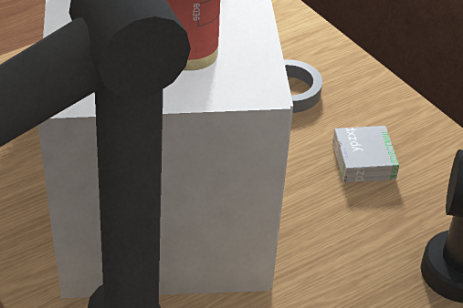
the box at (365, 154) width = 0.08 meters
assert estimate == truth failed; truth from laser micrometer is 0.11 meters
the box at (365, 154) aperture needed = 0.11 meters
